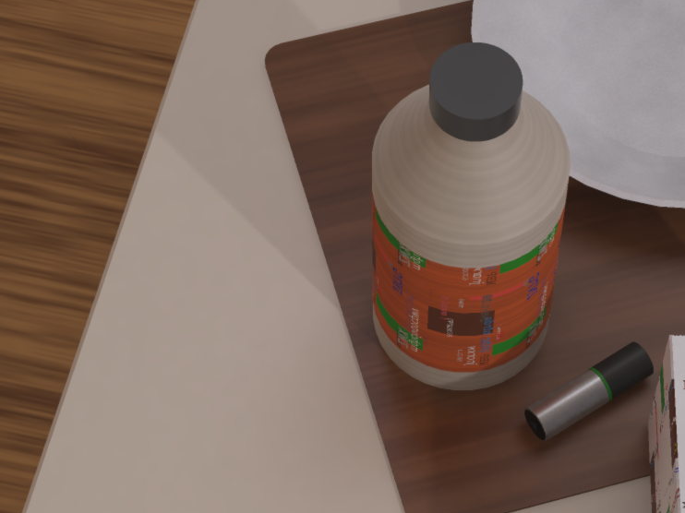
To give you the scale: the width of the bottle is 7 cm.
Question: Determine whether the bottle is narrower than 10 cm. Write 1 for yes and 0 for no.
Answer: 1

